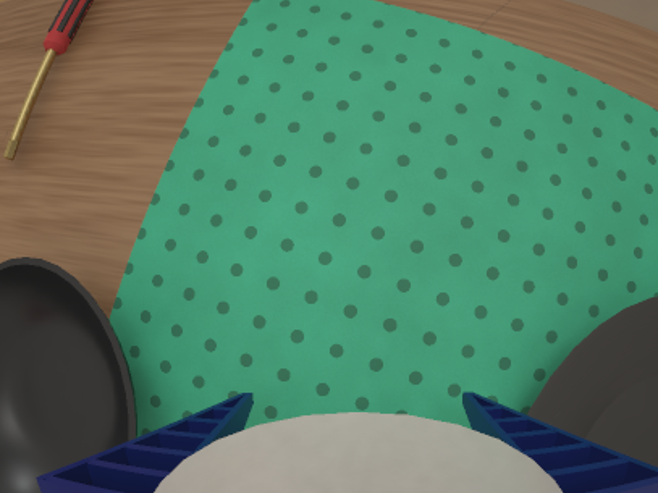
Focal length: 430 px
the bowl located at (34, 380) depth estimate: 16.9 centimetres.
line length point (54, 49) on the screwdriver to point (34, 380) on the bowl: 17.7 centimetres.
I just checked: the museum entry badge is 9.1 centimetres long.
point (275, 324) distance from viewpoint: 16.8 centimetres.
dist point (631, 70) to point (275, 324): 21.6 centimetres.
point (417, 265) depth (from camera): 16.7 centimetres.
